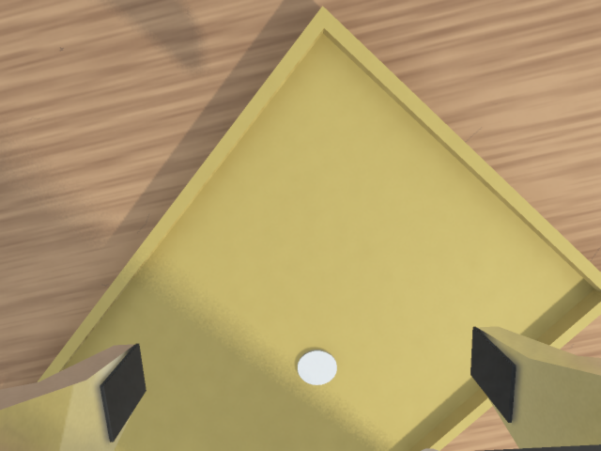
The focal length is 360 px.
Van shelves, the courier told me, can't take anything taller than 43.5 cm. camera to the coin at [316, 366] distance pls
About 21.3 cm

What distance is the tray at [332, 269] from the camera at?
About 19.9 cm

